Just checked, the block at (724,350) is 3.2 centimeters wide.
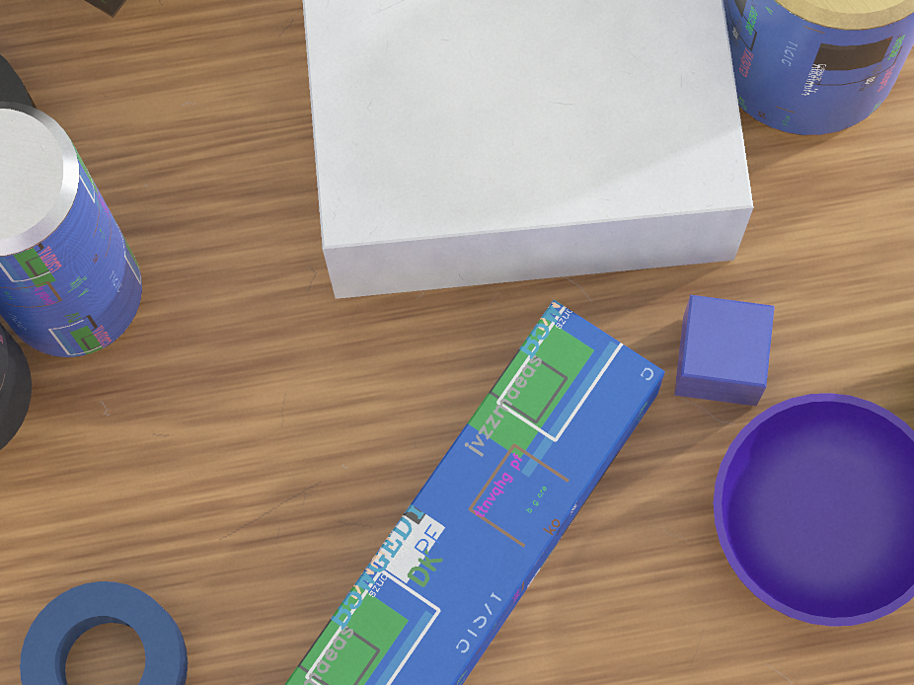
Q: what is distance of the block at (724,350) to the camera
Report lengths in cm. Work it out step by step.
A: Physical span = 3.2 cm (as stated)
Endpoints: (680, 345), (768, 356)
Span in pixels = √((768 − 680)² + (356 − 345)²) = 89 px
Focal length ≈ 2080 px
Distance from the camera = focal length × physical span / span in pixels = 2080 × 3.2 / 89 = 74.8 cm
